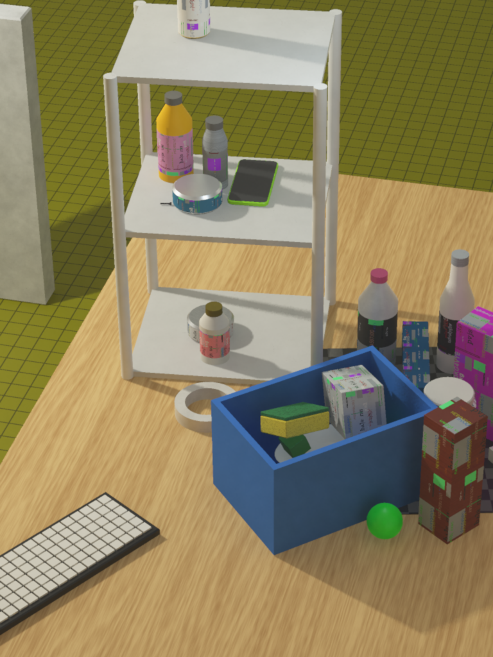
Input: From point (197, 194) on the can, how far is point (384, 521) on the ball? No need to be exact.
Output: about 65 cm
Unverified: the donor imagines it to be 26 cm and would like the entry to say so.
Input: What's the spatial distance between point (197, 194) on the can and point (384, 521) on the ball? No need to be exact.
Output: about 65 cm
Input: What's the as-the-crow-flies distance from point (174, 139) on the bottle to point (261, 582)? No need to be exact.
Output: about 80 cm
